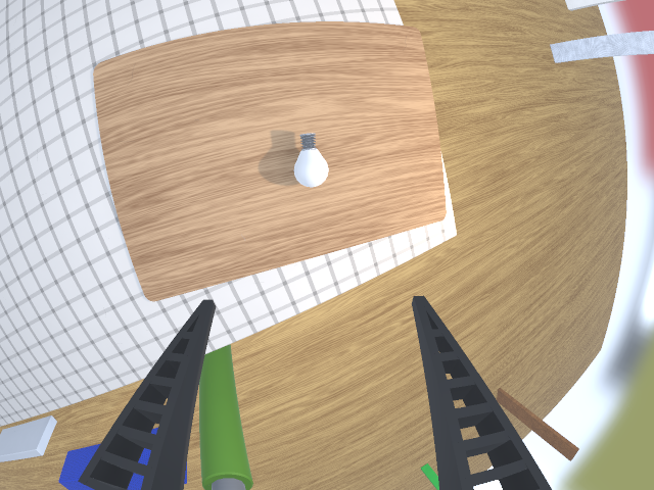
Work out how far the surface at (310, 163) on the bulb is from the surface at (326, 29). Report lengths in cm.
About 17 cm
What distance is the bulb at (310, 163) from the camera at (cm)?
About 28.7 cm
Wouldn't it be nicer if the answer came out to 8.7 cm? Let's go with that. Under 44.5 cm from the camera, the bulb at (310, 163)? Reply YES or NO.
YES
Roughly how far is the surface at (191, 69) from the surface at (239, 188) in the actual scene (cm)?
About 14 cm
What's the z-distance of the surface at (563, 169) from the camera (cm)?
About 182.7 cm
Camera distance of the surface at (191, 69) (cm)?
About 25.2 cm
